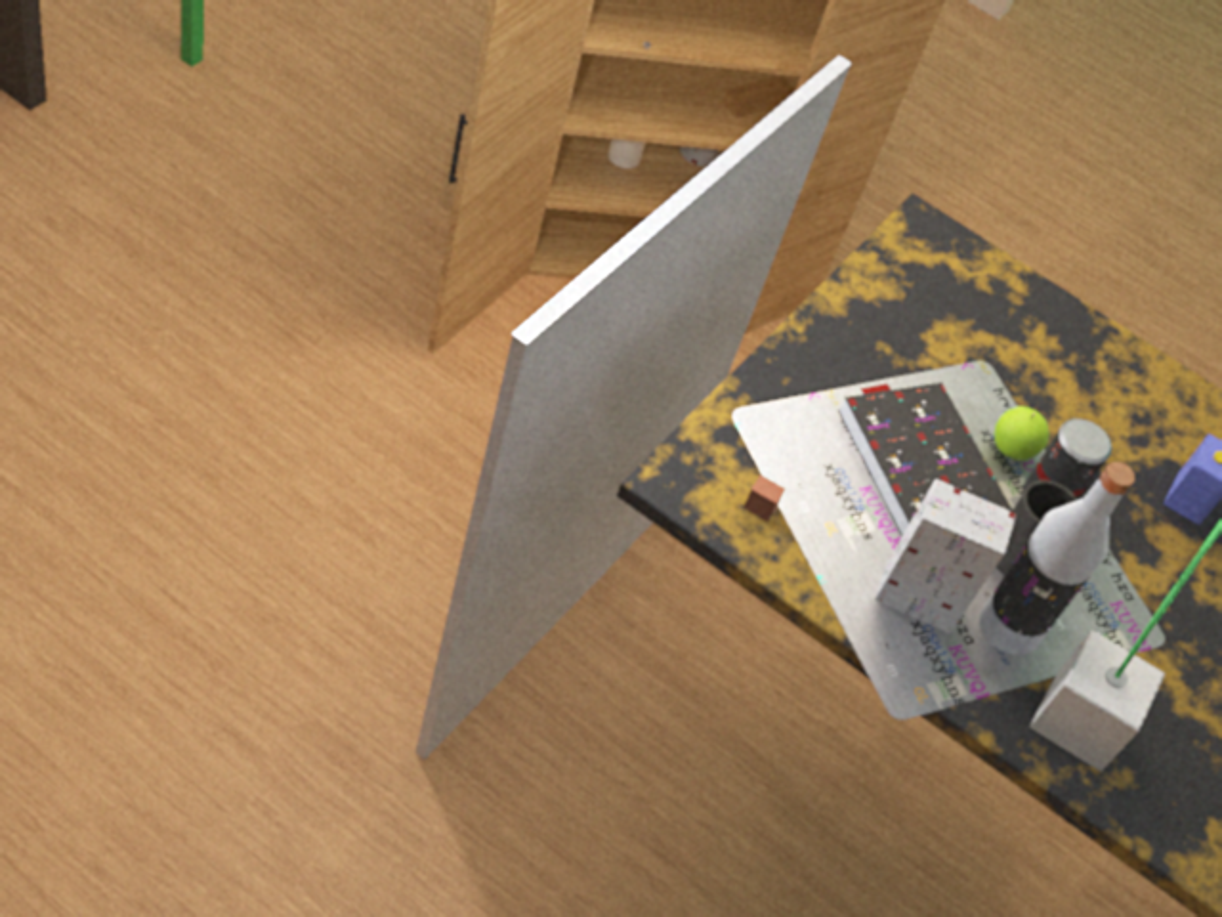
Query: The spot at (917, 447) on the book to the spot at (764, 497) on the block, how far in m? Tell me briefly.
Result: Around 0.23 m, point to point.
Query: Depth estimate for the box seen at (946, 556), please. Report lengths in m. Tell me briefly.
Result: Depth: 1.88 m.
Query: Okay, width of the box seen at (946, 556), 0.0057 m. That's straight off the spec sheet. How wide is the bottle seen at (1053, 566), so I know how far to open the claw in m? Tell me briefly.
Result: Just about 0.07 m.
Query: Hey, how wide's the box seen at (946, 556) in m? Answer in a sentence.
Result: That 0.0057 m doesn't fit this picture. I'd estimate 0.1 m.
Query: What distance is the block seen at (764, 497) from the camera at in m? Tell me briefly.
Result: About 1.99 m from the camera.
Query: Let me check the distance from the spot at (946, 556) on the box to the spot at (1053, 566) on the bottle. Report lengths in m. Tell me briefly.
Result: Somewhere around 0.11 m.
